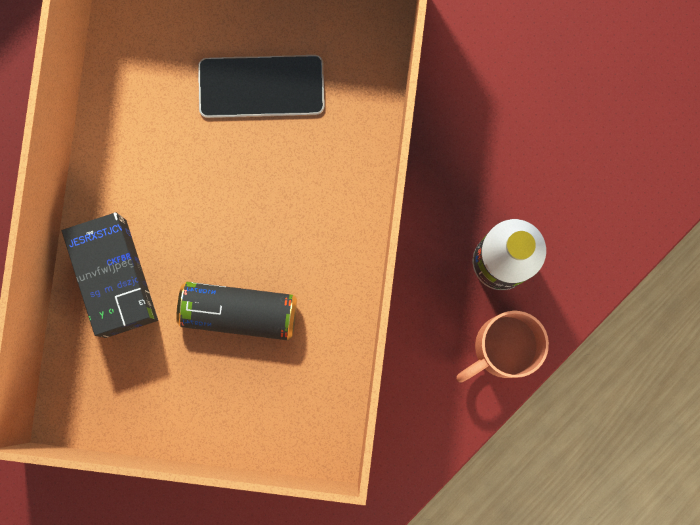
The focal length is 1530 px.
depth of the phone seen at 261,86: 1.81 m
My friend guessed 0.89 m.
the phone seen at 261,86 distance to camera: 1.81 m
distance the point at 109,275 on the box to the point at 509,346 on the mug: 0.47 m
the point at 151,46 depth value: 1.82 m
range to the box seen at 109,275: 1.72 m
